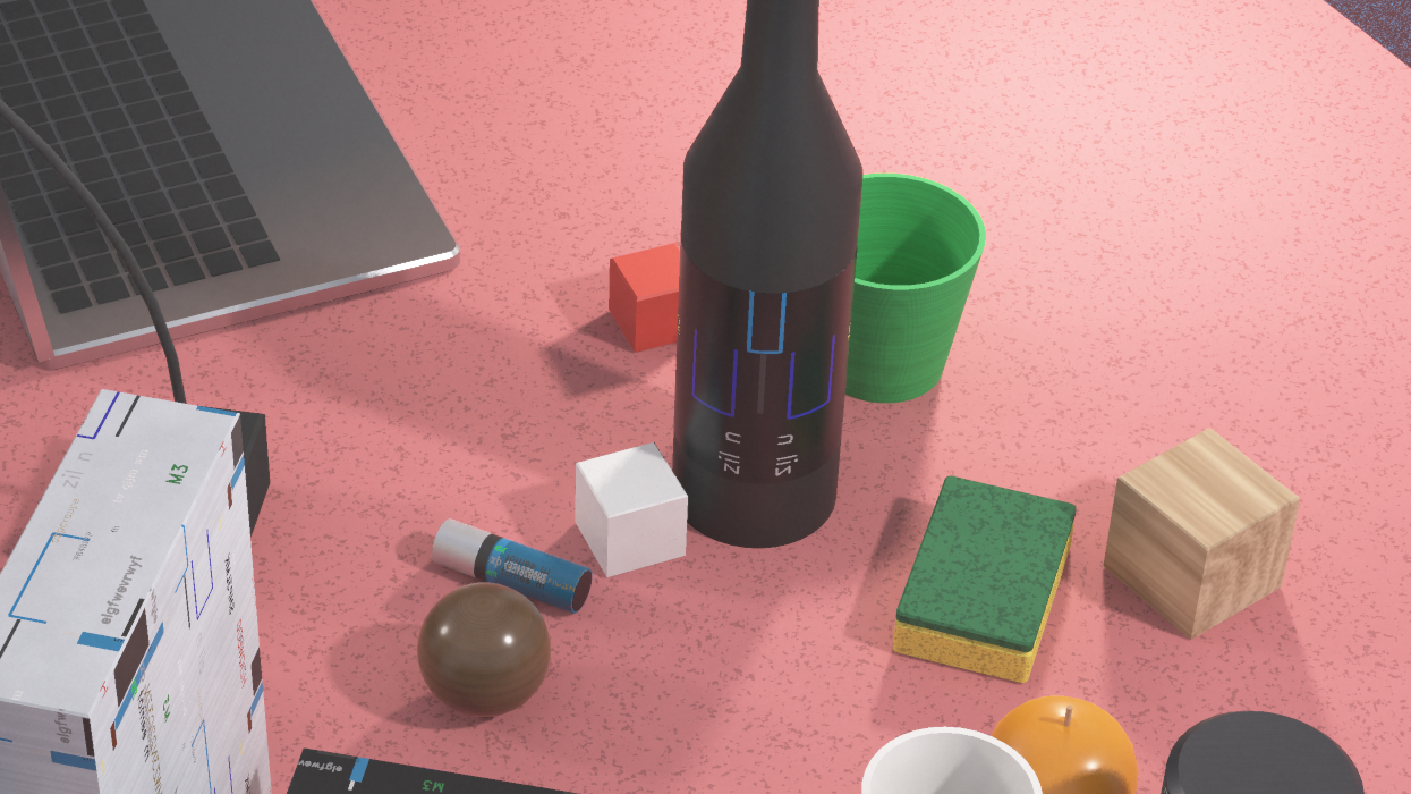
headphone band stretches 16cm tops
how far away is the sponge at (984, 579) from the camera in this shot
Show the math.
Physical size ≈ 6.3 cm
Edge pixels: (916, 556), (1053, 599)
Size in the image = √((1053 − 916)² + (599 − 556)²) = 144 px
Focal length ≈ 3200 px
Distance = focal length × physical size / size in the image = 3200 × 6.3 / 144 = 140.0 cm
